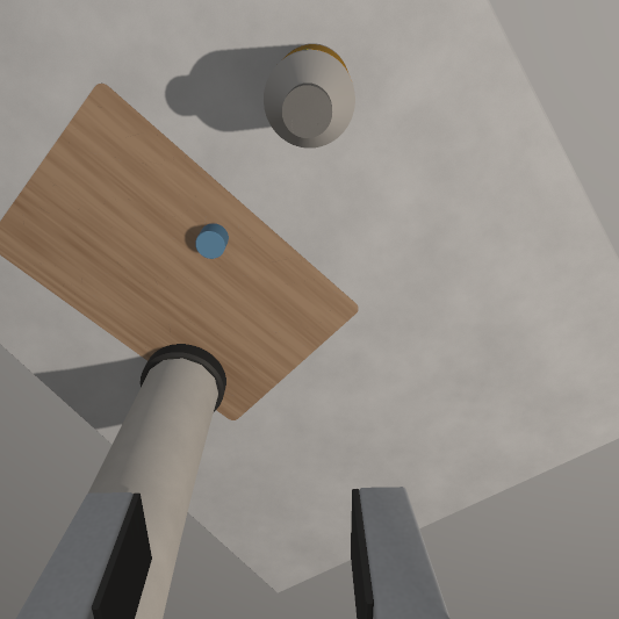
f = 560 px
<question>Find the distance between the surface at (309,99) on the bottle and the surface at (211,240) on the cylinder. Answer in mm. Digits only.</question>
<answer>216</answer>
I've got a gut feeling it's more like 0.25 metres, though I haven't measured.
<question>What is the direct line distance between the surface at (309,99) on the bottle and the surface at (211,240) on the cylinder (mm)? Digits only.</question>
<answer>216</answer>
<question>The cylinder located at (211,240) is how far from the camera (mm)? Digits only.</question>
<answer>517</answer>
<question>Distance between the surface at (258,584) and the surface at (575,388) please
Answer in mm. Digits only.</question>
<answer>1410</answer>
